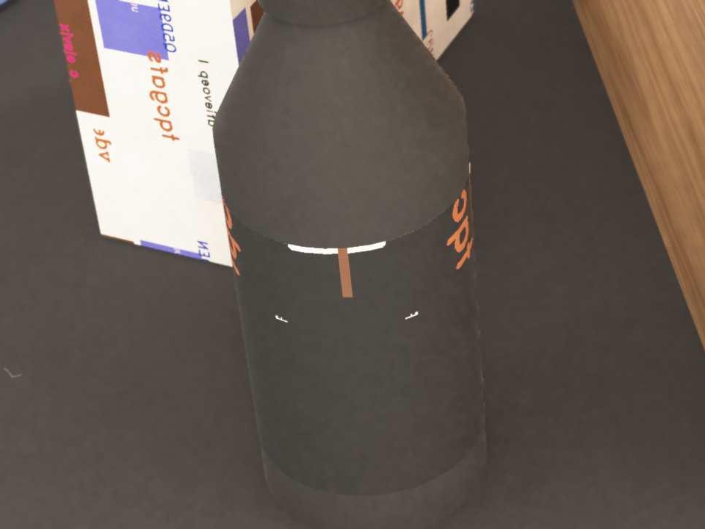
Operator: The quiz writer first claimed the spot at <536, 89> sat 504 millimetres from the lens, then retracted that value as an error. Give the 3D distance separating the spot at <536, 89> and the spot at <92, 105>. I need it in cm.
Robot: 15.6
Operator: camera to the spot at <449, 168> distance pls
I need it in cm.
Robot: 45.8
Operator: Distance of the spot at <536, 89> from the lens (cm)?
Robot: 66.6
